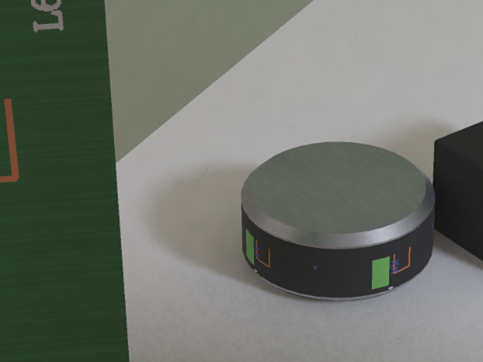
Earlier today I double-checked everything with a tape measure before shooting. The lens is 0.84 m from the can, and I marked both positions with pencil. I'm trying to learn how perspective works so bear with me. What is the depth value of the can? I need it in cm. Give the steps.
Depth = 84.0 cm (as stated)
There's nothing to calculate: the depth is 84.0 cm.
